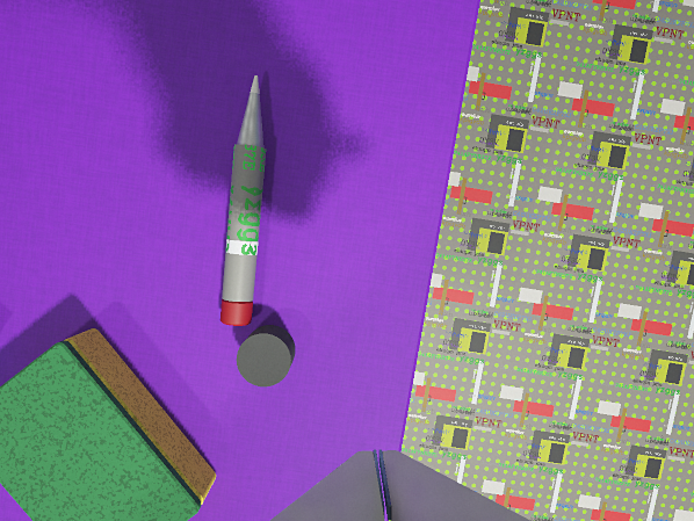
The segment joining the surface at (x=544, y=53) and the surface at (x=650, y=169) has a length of 351 millimeters.
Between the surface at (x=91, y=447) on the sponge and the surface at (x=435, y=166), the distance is 231 millimeters.
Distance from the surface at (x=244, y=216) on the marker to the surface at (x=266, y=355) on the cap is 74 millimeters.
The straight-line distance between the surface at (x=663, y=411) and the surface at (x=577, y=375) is 223 millimeters.
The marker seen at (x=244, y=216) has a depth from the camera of 244 millimeters.
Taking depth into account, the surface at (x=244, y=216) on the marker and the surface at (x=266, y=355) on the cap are 74 millimeters apart.
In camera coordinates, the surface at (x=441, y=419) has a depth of 1090 millimeters.
